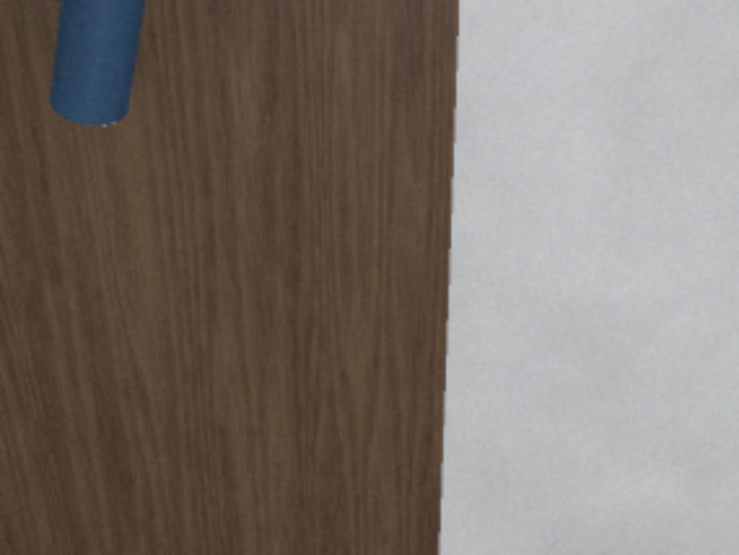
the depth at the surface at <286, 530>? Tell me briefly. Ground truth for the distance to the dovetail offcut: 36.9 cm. 40.4 cm.
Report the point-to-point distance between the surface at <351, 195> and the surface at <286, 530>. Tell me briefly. Estimated: 14.4 cm.
